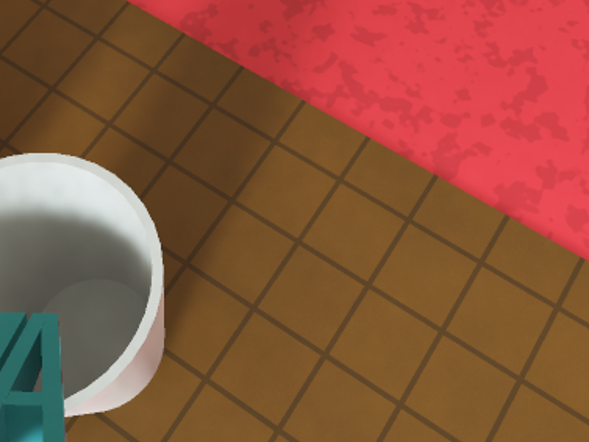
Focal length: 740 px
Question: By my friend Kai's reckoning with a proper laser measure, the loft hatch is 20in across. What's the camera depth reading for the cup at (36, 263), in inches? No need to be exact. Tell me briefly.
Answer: Estimated at 10in.

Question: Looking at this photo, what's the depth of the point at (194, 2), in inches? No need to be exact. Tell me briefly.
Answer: 14in from the camera.

